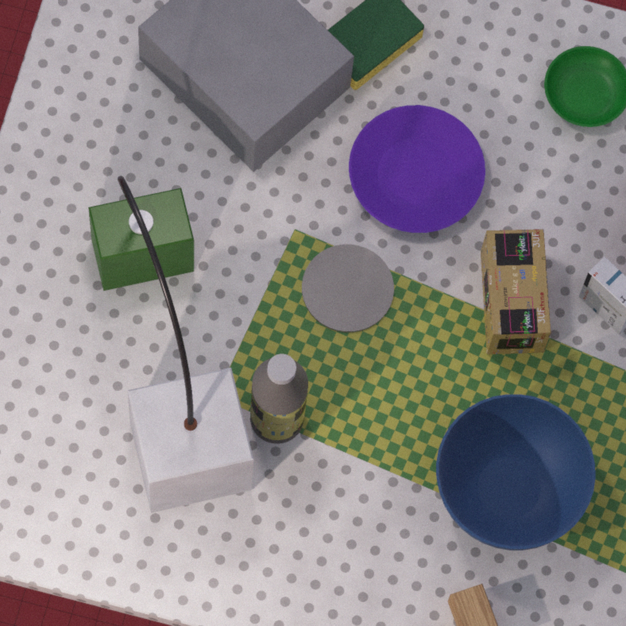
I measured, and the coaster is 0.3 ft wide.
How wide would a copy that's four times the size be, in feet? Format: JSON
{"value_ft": 1.2}
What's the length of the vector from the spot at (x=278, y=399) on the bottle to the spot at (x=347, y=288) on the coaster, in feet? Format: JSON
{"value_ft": 0.7}
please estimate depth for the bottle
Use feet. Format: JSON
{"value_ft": 8.9}
